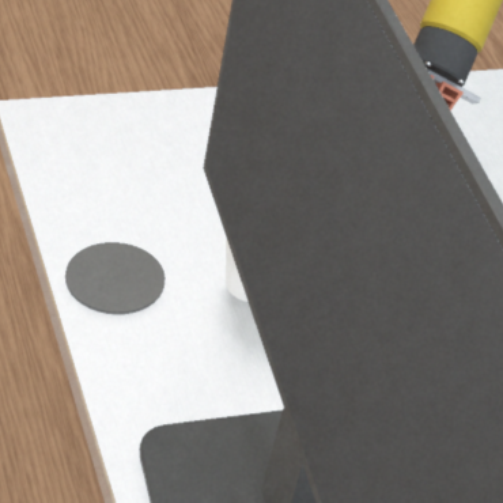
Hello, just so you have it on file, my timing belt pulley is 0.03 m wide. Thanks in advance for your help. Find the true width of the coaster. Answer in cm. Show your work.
Depth ≈ 122.6 cm
Edge pixels: (65, 278), (165, 278)
Apparent span = 165 - 65 = 100 px
Focal length ≈ 1280 px
Real span = depth × apparent span / focal length = 122.6 × 100 / 1280 = 9.6 cm
